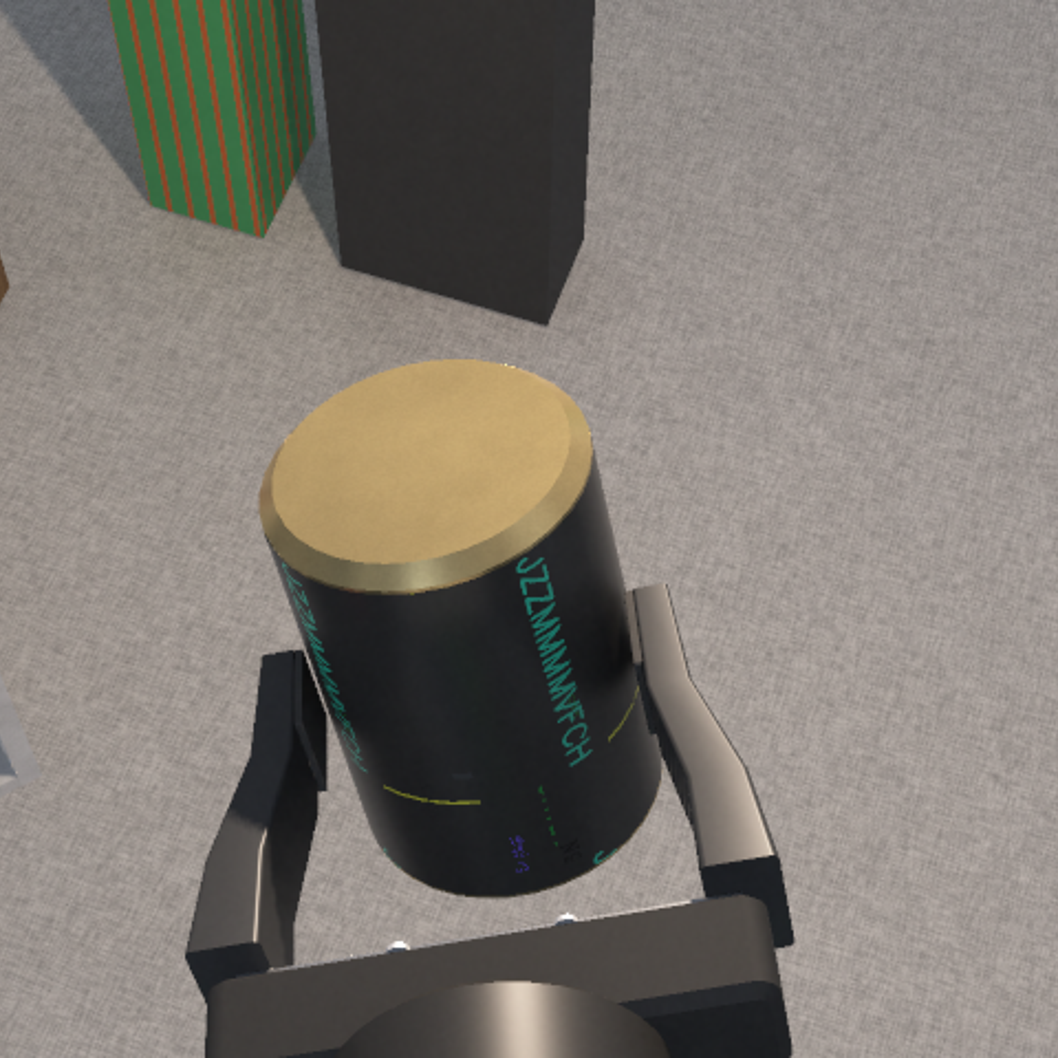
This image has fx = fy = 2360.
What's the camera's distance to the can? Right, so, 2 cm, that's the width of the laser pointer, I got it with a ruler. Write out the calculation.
Real span ≈ 7.2 cm
Endpoints: (317, 679), (623, 578)
Span in the image = sqrt((623 - 317)^2 + (679 - 578)^2) = 322 px
Distance = focal length * real span / span in the image = 2360 * 7.2 / 322 = 52.8 cm
